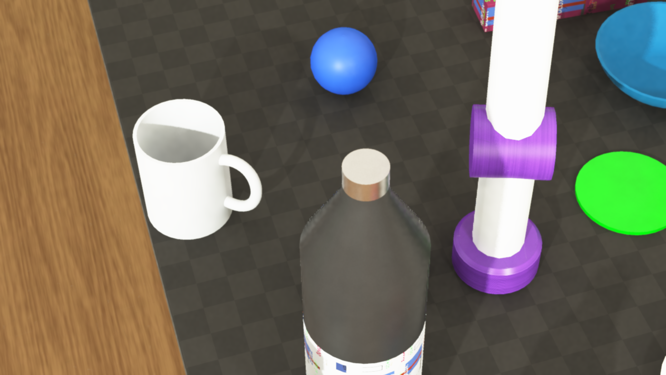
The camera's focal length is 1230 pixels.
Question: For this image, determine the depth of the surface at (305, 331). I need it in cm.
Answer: Maybe 88.2 cm.

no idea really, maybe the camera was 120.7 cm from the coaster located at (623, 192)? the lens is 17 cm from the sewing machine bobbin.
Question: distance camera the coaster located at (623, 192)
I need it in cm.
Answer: I'd estimate 115.1 cm.

